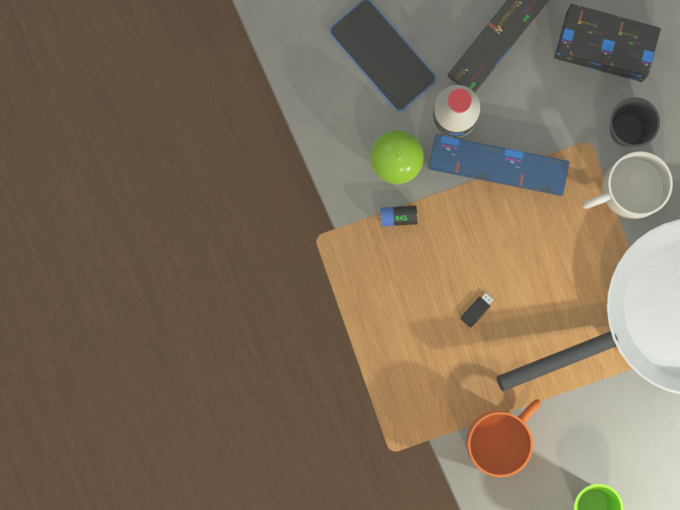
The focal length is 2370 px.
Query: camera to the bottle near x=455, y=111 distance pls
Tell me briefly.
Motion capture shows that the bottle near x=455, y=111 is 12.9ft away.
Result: Depth: 12.9ft.
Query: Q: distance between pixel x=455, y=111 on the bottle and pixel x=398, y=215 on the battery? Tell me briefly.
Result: I get 1ft.
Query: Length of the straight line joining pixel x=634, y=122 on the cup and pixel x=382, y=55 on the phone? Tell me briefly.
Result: Straight line: 1.5ft.
